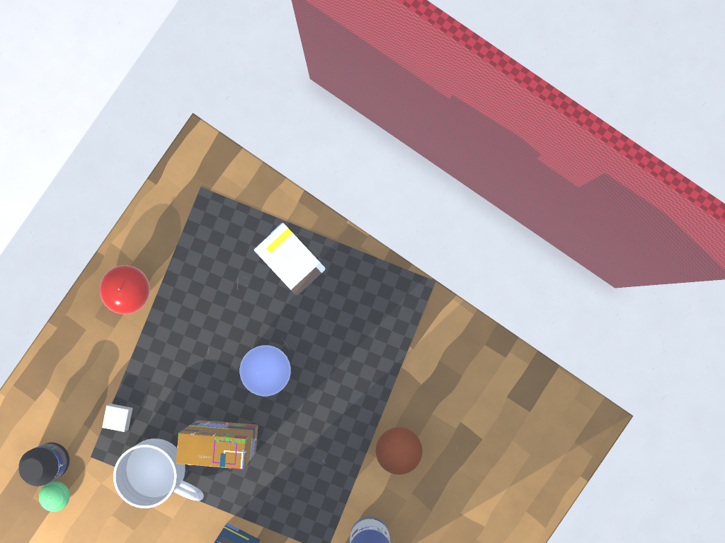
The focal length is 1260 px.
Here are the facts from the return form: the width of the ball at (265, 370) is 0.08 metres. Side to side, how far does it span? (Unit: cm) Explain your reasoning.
Actual size = 8.0 cm, as given
There's nothing to calculate: the width is 8.0 cm.
